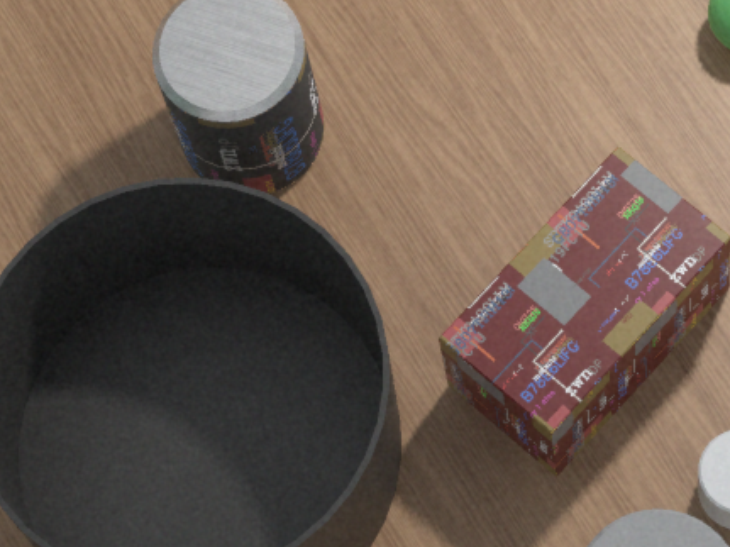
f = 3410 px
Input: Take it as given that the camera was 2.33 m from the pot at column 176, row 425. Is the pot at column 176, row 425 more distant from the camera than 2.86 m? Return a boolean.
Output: False
